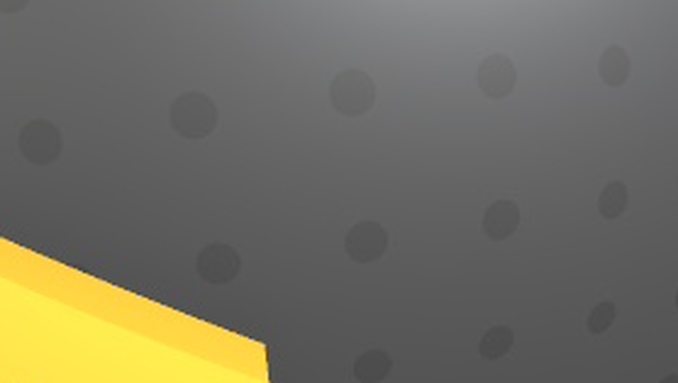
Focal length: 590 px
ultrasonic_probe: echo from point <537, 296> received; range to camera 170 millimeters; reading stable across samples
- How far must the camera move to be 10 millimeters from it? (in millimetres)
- 160 millimeters
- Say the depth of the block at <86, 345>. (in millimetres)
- about 128 millimeters
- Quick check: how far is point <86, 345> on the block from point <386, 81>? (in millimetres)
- about 96 millimeters
